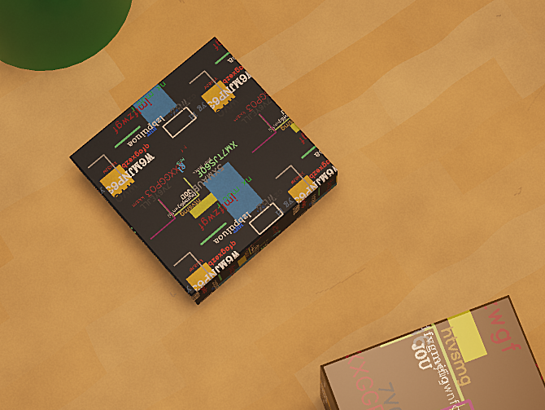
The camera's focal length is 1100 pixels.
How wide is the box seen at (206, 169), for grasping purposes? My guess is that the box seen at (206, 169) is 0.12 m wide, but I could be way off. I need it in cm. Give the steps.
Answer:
Distance ≈ 49.2 cm
Edges: (133, 231), (278, 105)
Span in the image = √((278 - 133)² + (231 - 105)²) = 192 px
Actual span = distance · span in the image / focal length = 49.2 · 192 / 1100 = 8.6 cm
